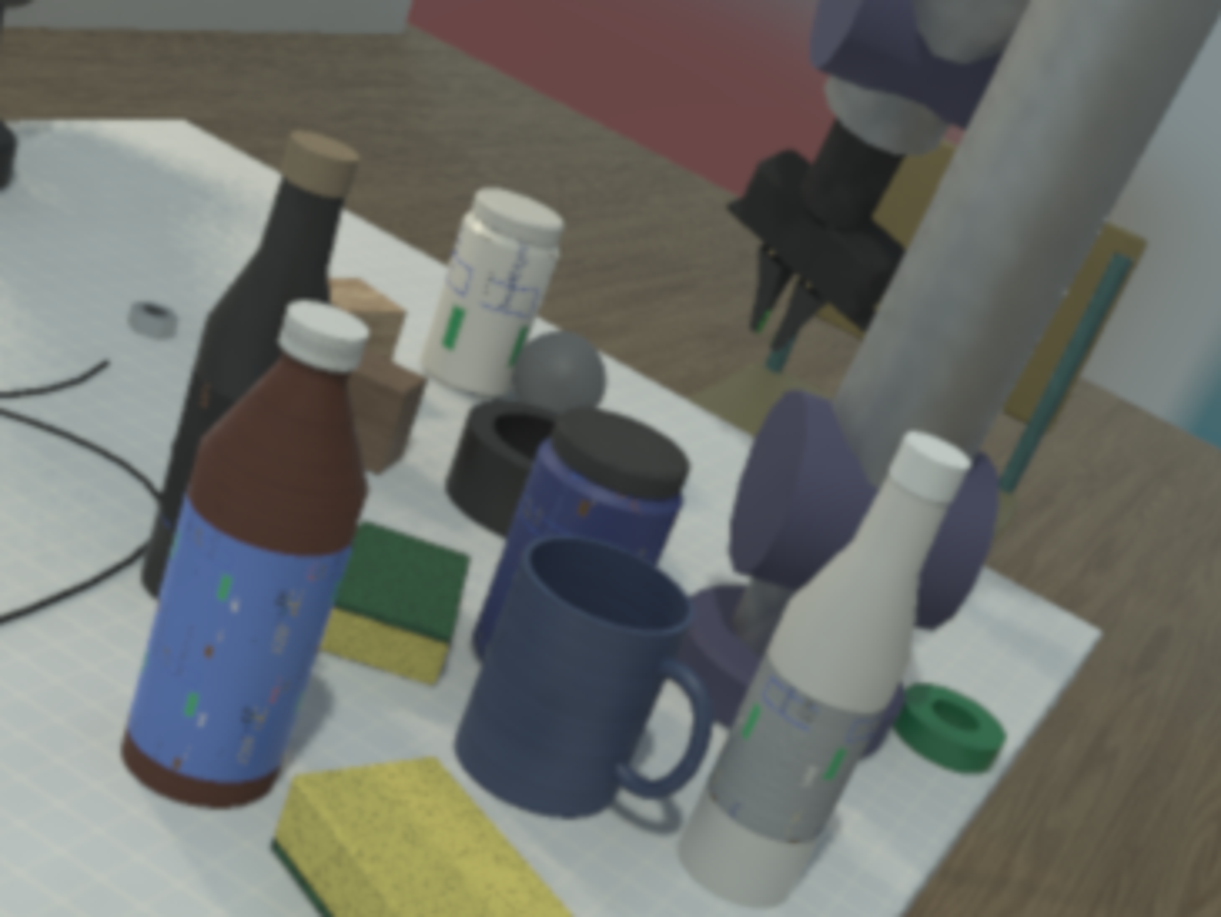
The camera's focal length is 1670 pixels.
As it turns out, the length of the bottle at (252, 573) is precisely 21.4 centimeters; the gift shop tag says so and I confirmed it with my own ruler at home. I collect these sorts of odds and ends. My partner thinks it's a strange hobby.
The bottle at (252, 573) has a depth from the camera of 63.9 centimeters.
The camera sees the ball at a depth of 115 centimeters.
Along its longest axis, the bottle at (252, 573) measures 21.4 centimeters.
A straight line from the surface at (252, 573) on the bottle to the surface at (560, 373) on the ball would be 54.1 centimeters long.
